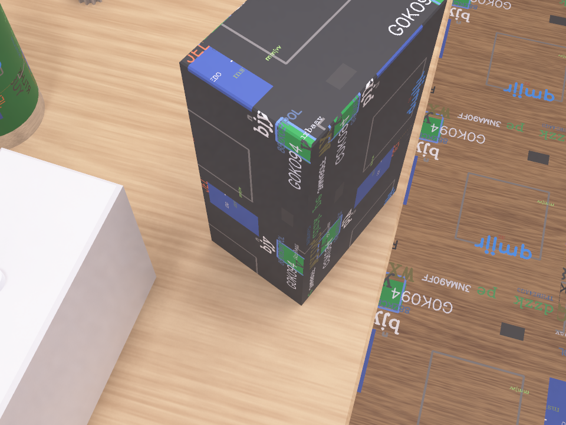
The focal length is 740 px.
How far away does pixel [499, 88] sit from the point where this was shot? 1644 mm
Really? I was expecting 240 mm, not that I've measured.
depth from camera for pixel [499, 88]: 1644 mm
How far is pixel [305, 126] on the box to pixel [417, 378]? 1119 mm
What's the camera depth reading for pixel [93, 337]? 363 mm
